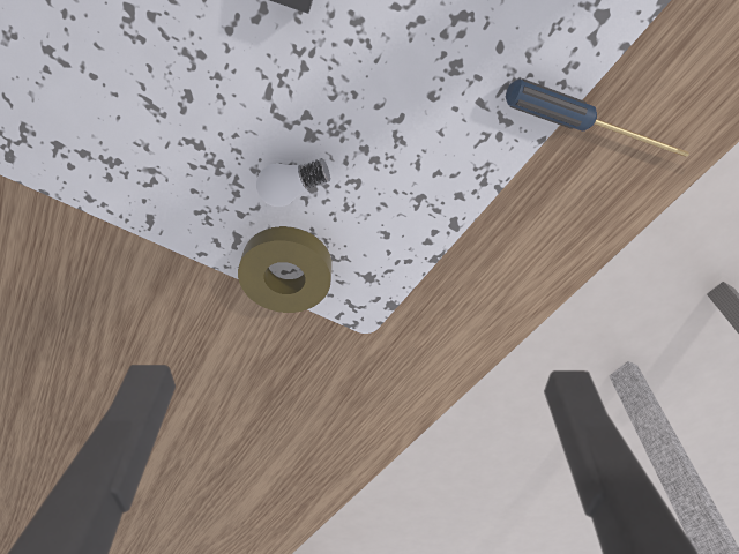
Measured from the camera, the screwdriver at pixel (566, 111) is 31.7 cm away.
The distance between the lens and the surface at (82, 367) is 48.4 cm.
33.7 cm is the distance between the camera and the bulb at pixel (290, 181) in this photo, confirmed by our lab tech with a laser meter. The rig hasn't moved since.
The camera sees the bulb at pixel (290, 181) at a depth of 33.7 cm.
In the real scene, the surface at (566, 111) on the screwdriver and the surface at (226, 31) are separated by 21.1 cm, point to point.
